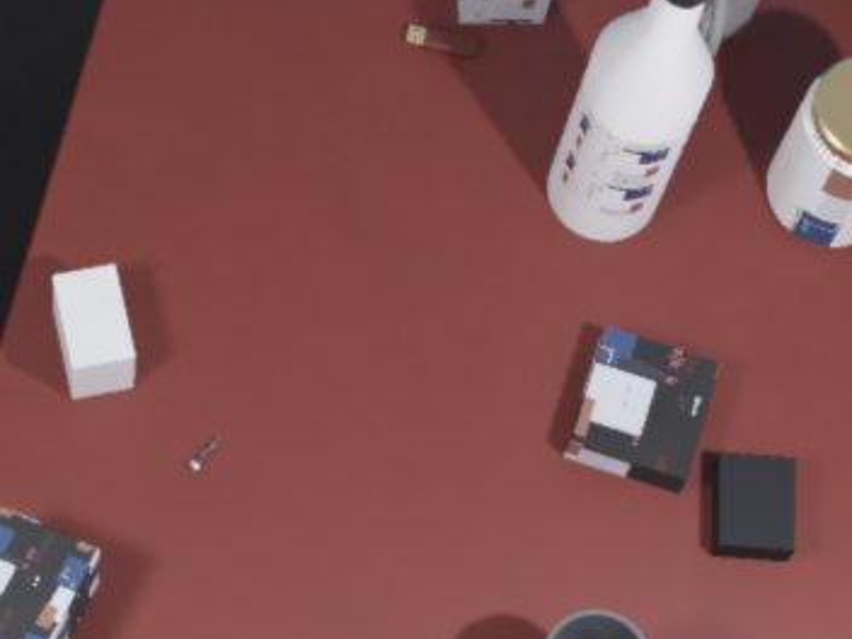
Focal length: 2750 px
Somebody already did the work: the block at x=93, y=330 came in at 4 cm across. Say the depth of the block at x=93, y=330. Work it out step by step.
True size ≈ 4.0 cm (given)
Endpoints: (62, 338), (125, 324)
Size in the image = √((125 - 62)² + (338 - 324)²) = 65 px
Depth = focal length × true size / size in the image = 2750 × 4.0 / 65 = 169.2 cm
